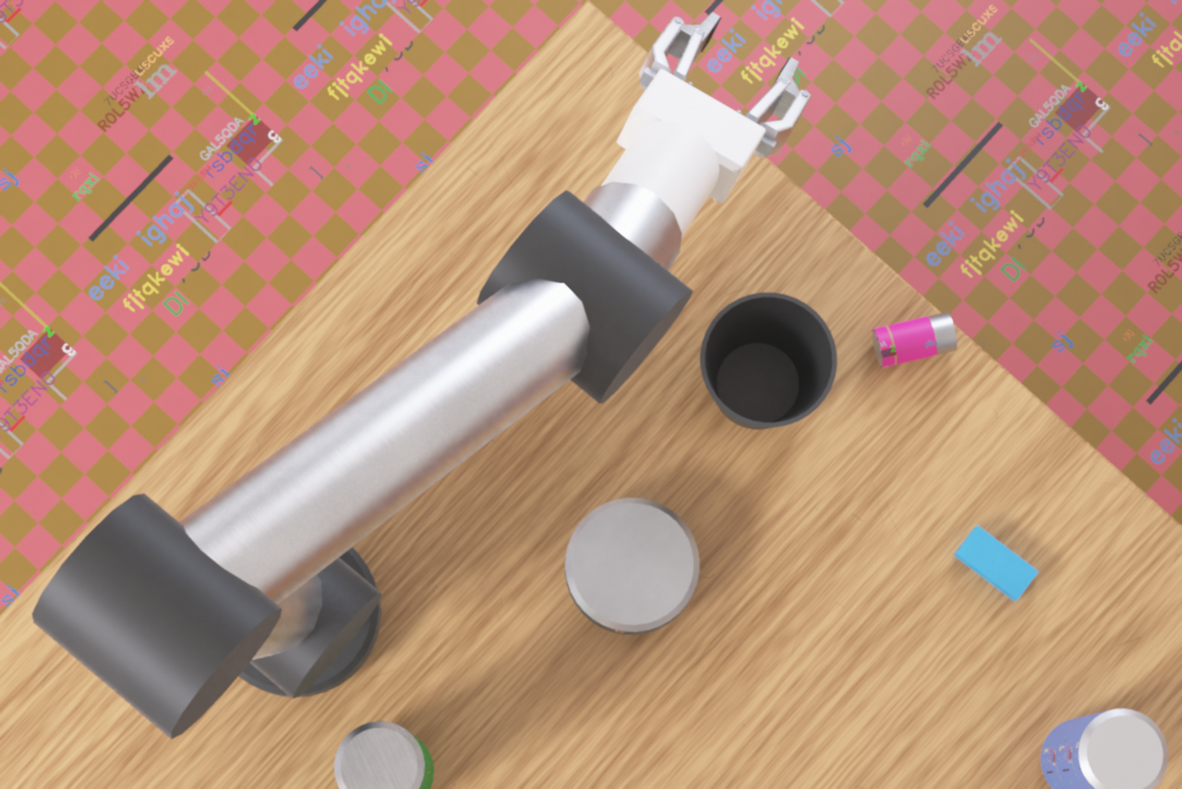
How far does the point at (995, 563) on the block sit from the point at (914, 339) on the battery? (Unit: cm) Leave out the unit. 15
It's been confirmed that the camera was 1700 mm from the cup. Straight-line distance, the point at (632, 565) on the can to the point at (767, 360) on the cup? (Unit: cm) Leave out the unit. 16
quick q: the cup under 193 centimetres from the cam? yes
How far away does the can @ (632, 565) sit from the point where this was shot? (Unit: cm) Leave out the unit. 165
